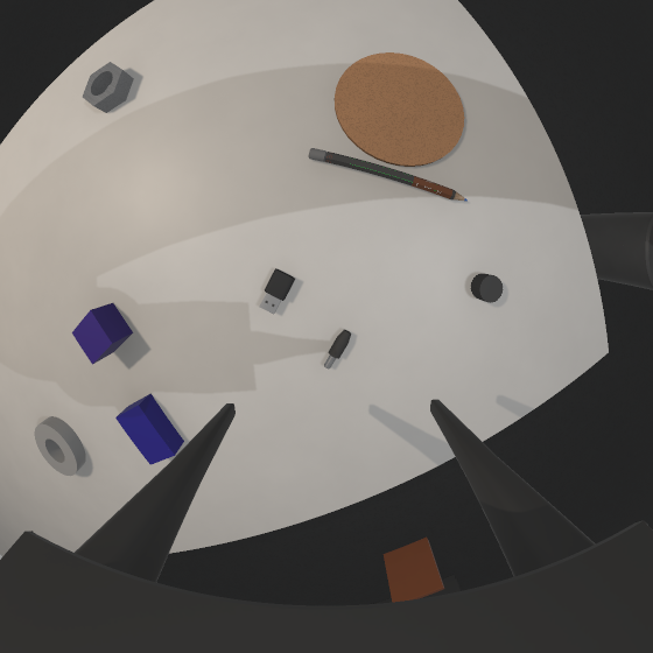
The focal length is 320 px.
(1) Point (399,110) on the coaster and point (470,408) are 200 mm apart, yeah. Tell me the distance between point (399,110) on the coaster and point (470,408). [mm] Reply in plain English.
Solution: It comes to 200 mm.
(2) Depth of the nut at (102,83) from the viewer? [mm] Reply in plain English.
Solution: It's 135 mm away.
